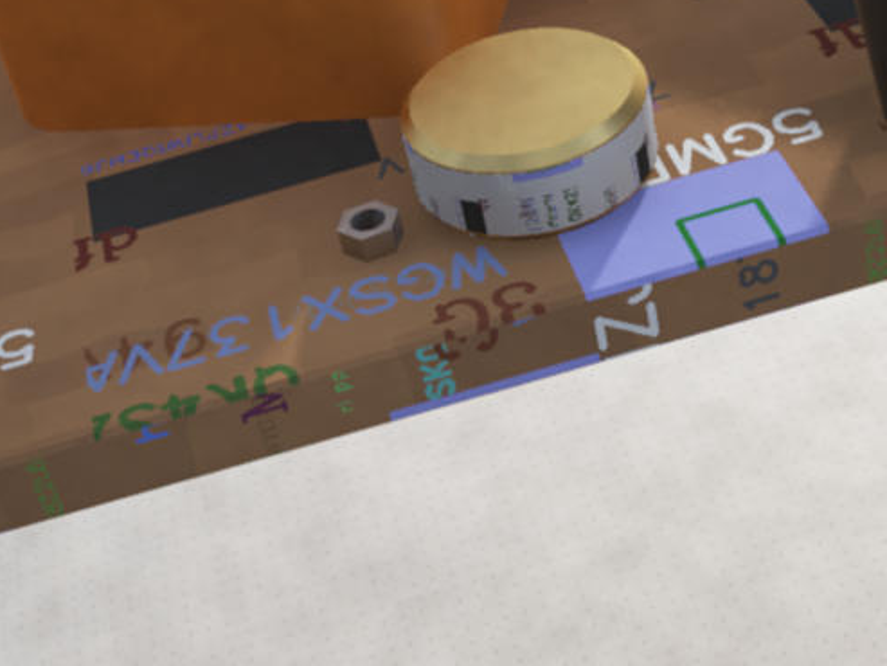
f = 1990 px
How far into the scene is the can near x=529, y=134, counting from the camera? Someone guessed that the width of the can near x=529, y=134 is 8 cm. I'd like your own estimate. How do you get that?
Real span ≈ 8.3 cm
Edge pixels: (407, 154), (652, 113)
Span in pixels = √((652 − 407)² + (154 − 113)²) = 248 px
Distance from the camera = focal length × real span / span in pixels = 1990 × 8.3 / 248 = 66.6 cm
